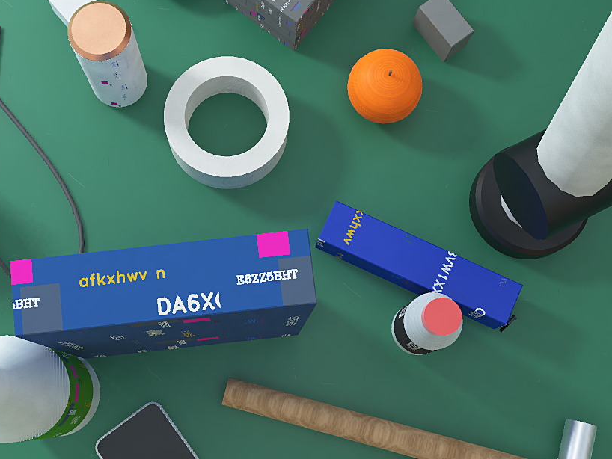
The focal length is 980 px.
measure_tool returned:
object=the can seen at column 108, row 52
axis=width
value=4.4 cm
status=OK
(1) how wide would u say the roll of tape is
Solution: 9.9 cm
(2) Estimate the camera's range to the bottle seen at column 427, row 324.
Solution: 68.4 cm
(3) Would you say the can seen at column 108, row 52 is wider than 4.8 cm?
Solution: no
